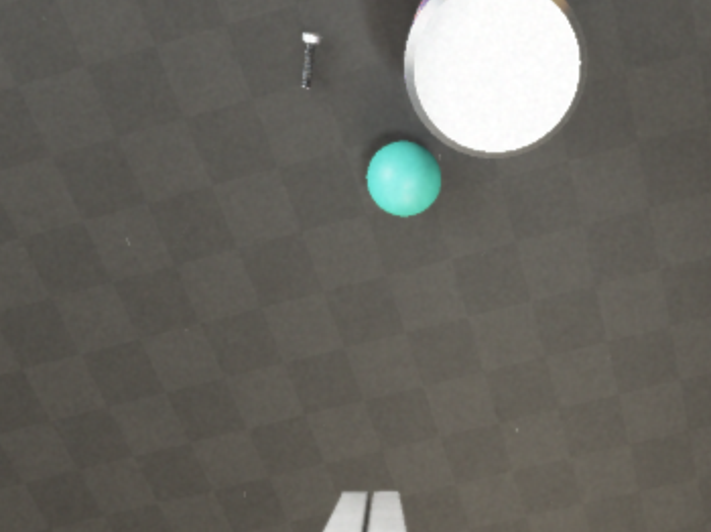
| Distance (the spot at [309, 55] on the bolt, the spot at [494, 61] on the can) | 14 centimeters. |
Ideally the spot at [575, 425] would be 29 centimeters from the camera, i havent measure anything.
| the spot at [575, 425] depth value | 49 centimeters. |
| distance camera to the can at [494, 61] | 31 centimeters. |
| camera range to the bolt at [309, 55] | 42 centimeters. |
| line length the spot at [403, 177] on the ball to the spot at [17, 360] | 28 centimeters. |
